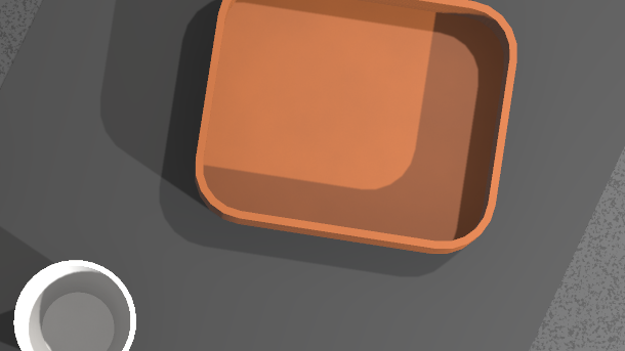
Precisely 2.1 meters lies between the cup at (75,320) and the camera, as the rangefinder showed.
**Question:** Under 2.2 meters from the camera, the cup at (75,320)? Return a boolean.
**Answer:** true

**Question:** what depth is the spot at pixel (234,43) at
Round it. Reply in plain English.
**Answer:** 2.1 meters from the camera.

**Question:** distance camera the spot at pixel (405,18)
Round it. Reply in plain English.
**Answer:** The depth is 2.1 meters.

